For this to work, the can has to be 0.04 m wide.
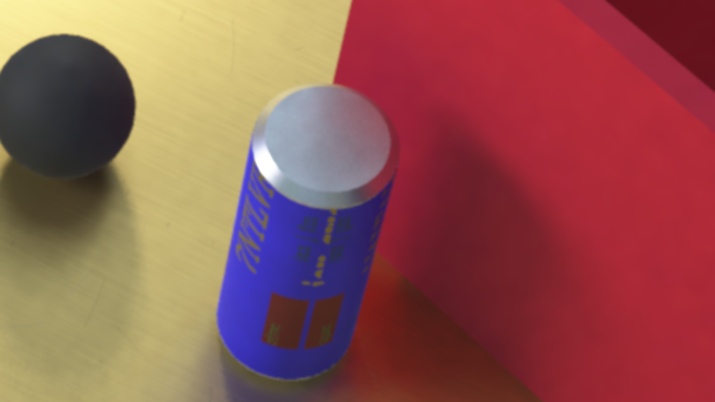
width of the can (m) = 0.05
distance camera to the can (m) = 1.39
